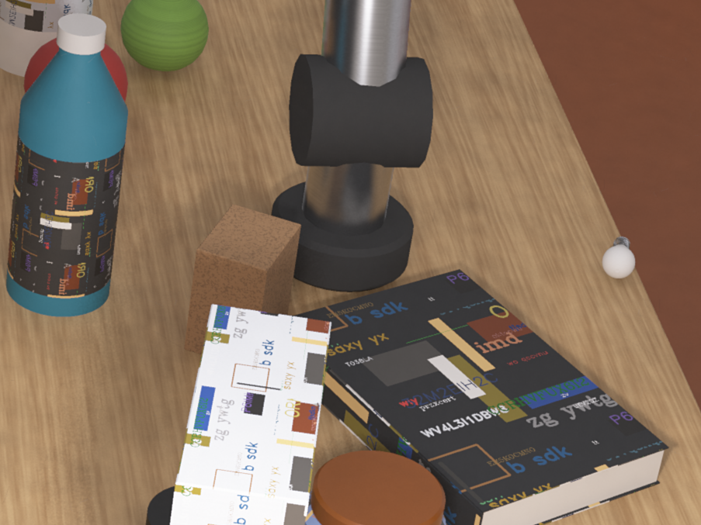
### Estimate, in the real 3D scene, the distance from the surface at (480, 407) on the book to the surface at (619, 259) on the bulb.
0.8 feet

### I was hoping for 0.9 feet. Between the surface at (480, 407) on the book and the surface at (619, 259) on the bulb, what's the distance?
0.8 feet

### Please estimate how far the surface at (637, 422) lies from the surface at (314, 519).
1 foot

